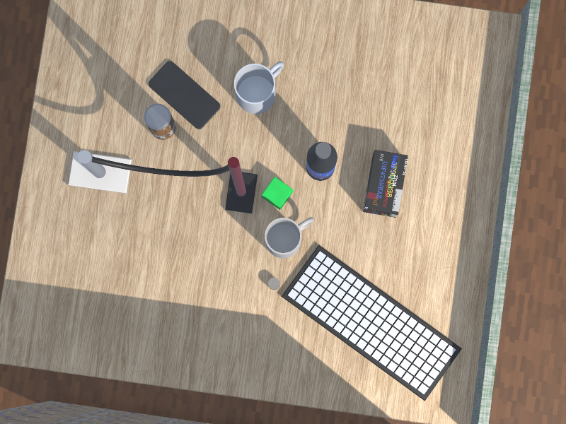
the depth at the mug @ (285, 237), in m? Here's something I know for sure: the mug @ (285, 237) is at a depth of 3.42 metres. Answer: 3.42 metres
